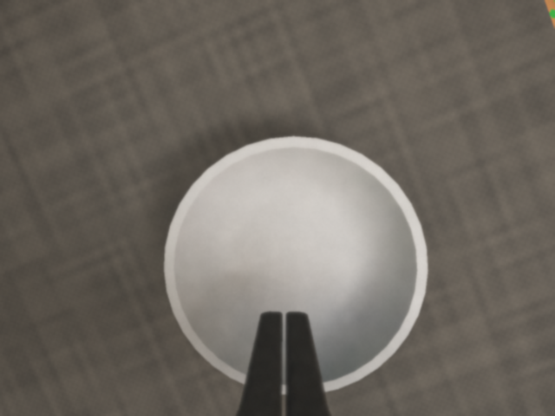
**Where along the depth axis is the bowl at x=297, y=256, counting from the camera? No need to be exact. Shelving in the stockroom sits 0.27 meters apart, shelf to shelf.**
0.13 meters.

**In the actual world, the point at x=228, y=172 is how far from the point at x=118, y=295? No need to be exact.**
0.06 meters.

